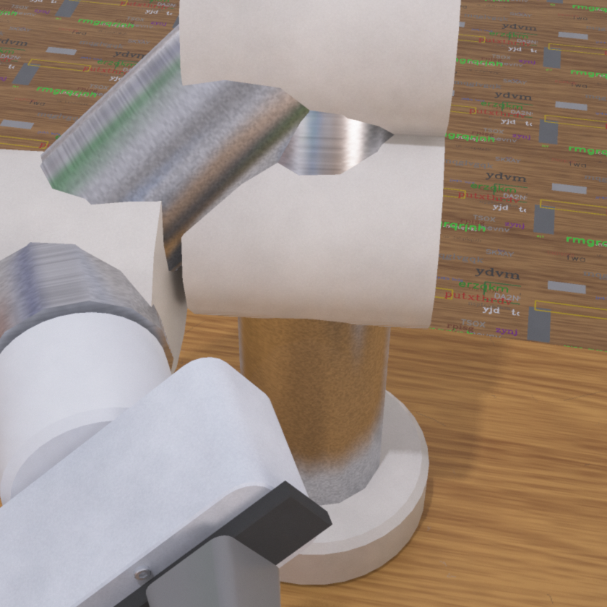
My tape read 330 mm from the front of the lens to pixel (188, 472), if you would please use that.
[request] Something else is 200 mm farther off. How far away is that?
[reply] 530 mm
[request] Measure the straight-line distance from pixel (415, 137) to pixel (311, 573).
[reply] 229 mm
